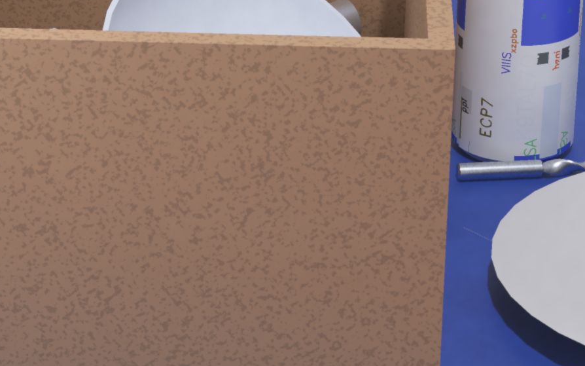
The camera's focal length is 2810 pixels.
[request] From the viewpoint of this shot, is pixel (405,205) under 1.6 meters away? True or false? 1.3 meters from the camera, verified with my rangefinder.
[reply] True.
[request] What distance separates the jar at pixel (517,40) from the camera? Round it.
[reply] 1.6 meters.
